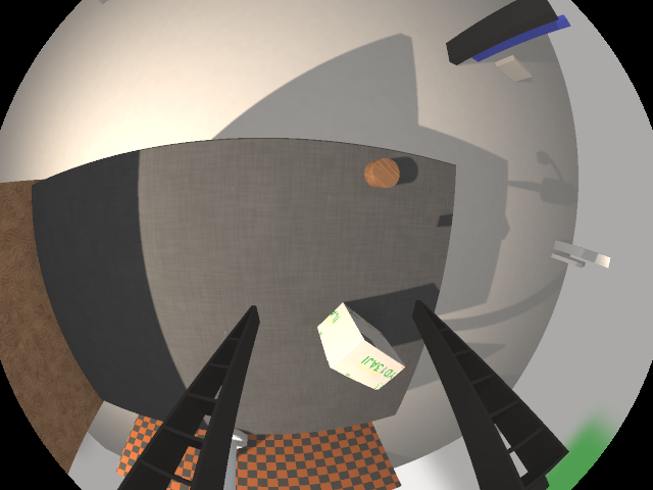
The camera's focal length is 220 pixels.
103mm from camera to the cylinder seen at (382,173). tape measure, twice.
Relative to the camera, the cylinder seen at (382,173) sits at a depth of 103mm.
